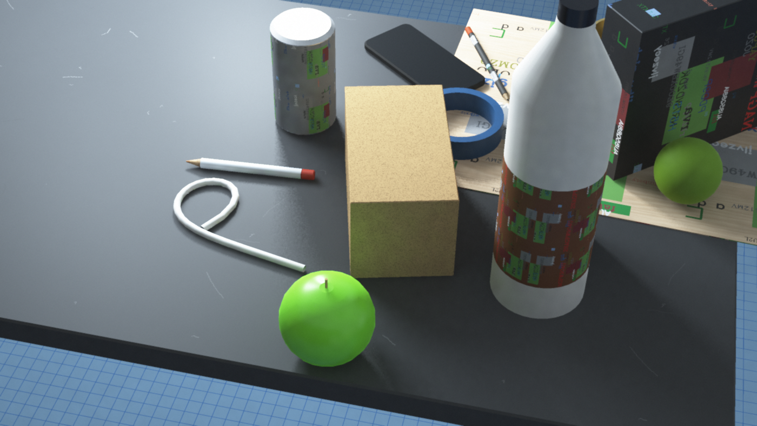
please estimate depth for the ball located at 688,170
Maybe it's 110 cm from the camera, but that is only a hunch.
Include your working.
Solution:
True size ≈ 6.5 cm
Opposite edges: (653, 170), (722, 170)
Apparent size = 722 − 653 = 69 px
Focal length ≈ 1200 px
Depth = focal length × true size / apparent size = 1200 × 6.5 / 69 = 113.0 cm
